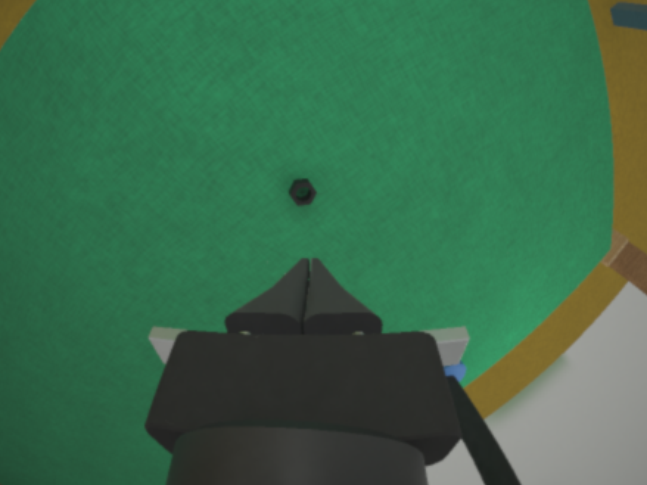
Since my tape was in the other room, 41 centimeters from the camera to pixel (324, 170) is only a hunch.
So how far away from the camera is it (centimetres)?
26.2
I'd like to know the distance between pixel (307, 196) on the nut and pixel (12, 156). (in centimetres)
26.3
